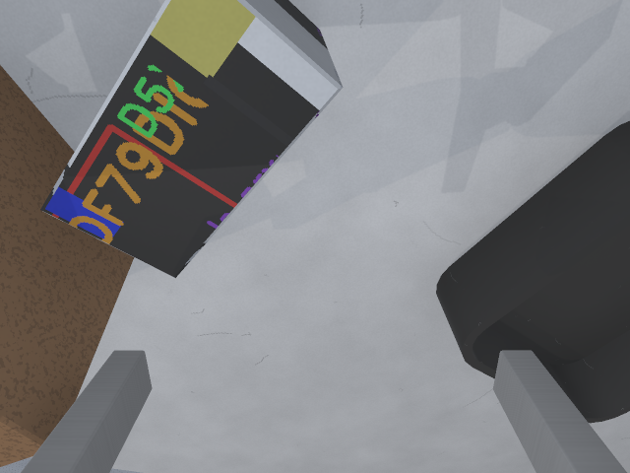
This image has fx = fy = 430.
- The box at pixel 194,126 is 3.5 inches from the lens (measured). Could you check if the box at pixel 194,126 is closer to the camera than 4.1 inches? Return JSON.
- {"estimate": true}
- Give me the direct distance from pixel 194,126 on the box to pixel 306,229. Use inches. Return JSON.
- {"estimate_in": 3.6}
